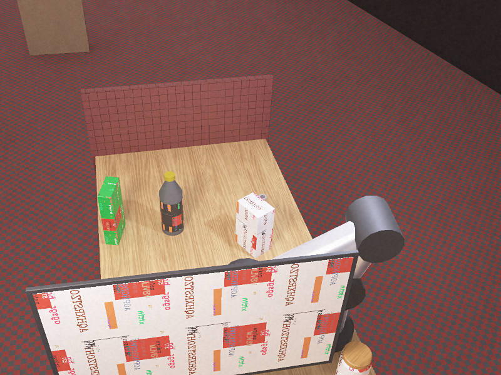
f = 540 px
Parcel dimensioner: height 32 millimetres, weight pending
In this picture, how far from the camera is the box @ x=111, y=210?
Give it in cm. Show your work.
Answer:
Actual size ≈ 19.9 cm
Endpoints: (106, 176), (116, 244)
Apparent size = √((116 − 106)² + (244 − 176)²) = 69 px
Distance = focal length × actual size / apparent size = 540 × 19.9 / 69 = 155.7 cm
